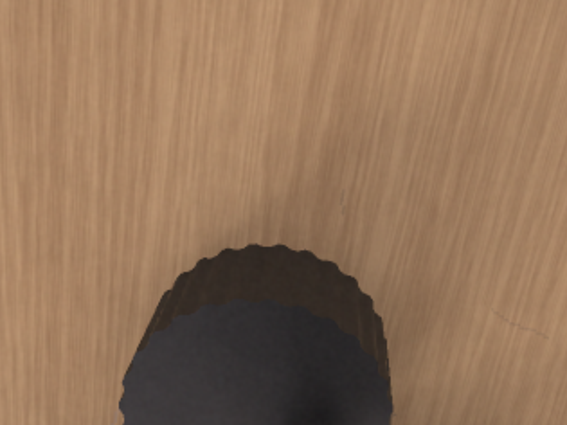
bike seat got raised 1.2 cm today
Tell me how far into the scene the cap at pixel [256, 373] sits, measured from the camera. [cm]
15.2 cm.
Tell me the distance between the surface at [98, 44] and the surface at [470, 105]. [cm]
7.4 cm.
